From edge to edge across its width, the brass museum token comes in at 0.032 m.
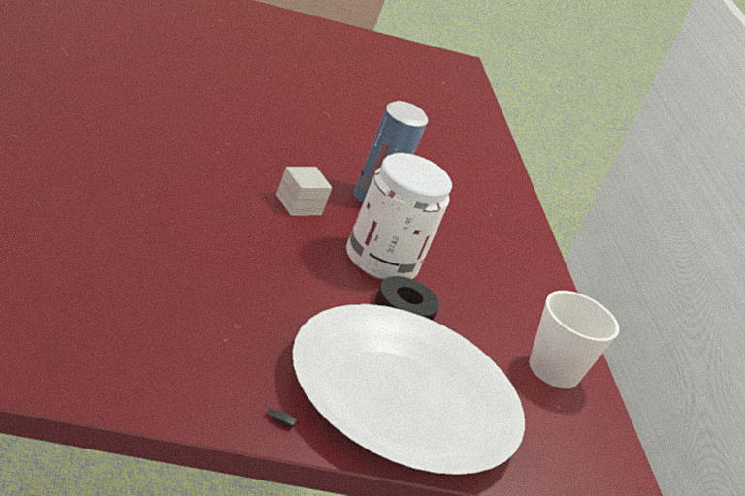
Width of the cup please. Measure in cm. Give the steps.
Distance ~ 142.5 cm
Opposite edges: (541, 317), (595, 361)
Span in the image = sqrt((595 - 541)**2 + (361 - 317)**2) = 70 px
Focal length ~ 1320 px
Actual span = distance * span in the image / focal length = 142.5 * 70 / 1320 = 7.6 cm
